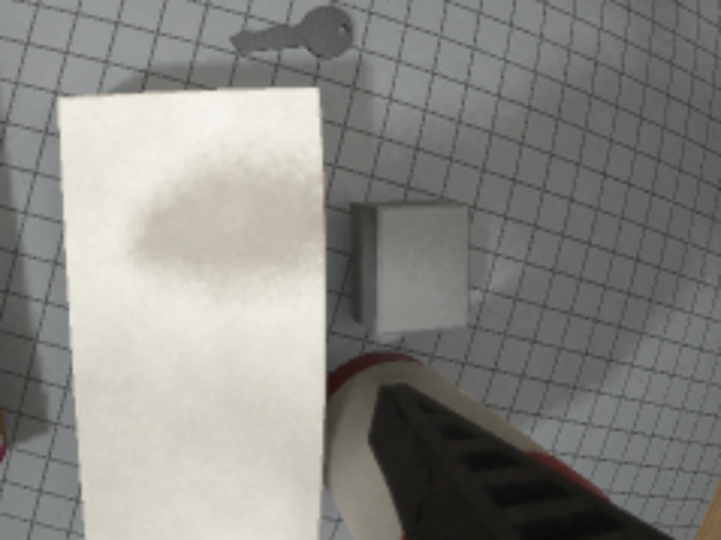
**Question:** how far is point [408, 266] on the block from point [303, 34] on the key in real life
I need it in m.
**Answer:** 0.087

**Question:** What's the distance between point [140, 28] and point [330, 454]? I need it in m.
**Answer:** 0.155

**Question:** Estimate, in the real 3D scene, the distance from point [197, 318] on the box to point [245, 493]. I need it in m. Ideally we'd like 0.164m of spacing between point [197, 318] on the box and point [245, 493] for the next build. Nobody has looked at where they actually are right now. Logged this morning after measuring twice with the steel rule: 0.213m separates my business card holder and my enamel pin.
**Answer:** 0.058

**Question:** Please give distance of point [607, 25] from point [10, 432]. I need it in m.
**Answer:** 0.285

